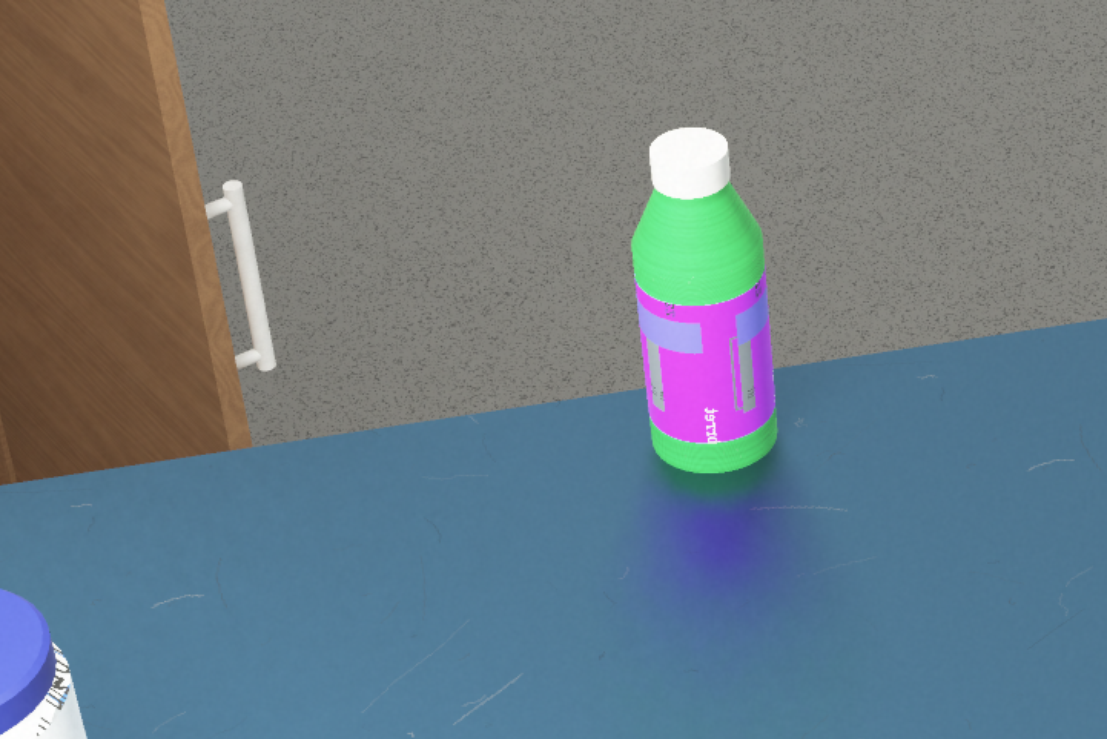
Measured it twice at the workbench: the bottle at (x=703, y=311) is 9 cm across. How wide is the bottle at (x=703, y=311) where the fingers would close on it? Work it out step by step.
Real size ≈ 9.0 cm (as stated)
So the width is 9.0 cm.
